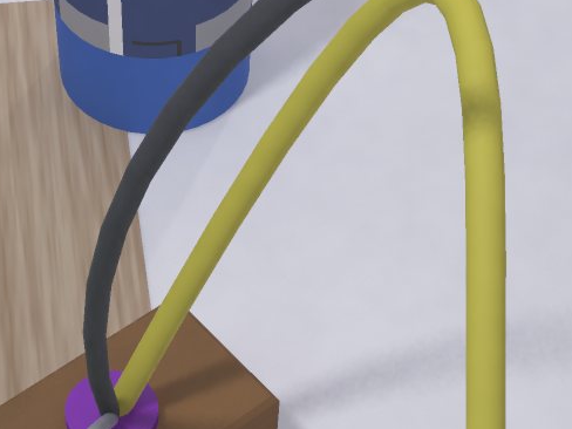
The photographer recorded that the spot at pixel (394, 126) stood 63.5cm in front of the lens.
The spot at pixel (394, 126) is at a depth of 63.5cm.
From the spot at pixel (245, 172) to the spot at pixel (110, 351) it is 10.7cm.
